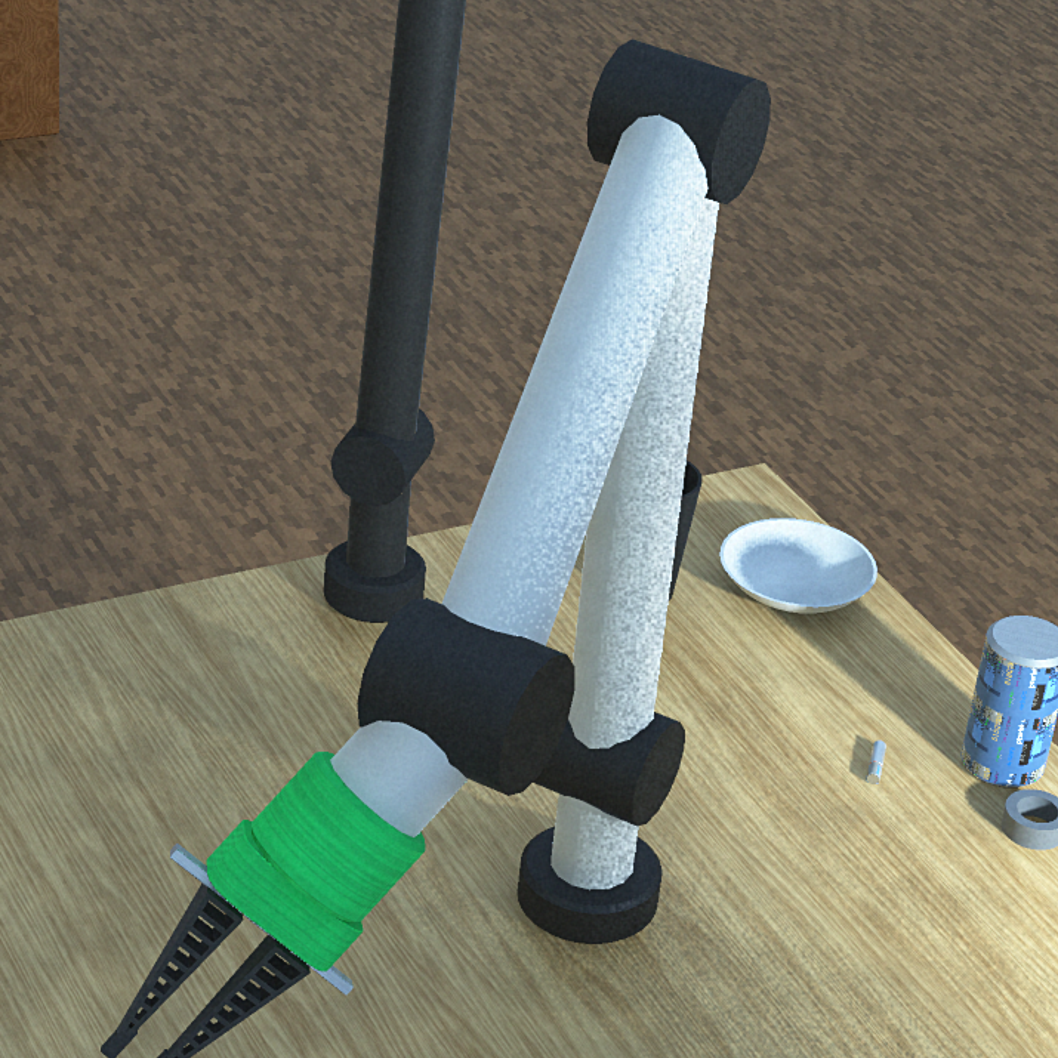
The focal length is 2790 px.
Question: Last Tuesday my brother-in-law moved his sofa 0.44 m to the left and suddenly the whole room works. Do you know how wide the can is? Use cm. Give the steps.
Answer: Depth ~ 211.5 cm
Edges: (974, 692), (1056, 711)
Size in the image = sqrt((1056 - 974)**2 + (711 - 692)**2) = 84 px
Actual size = depth * size in the image / focal length = 211.5 * 84 / 2790 = 6.4 cm
